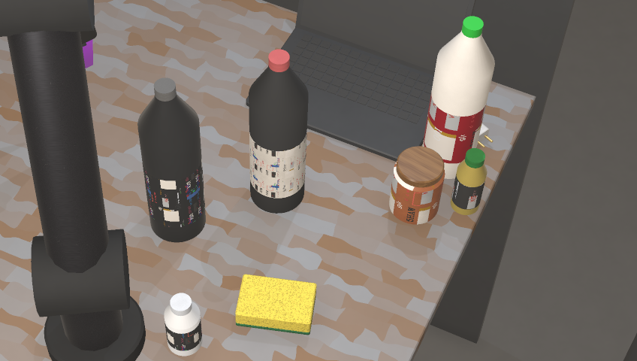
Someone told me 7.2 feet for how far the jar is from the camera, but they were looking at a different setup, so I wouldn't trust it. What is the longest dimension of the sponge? The true length of the sponge, not its pixel size, is 0.4 feet.
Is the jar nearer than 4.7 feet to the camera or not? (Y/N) N
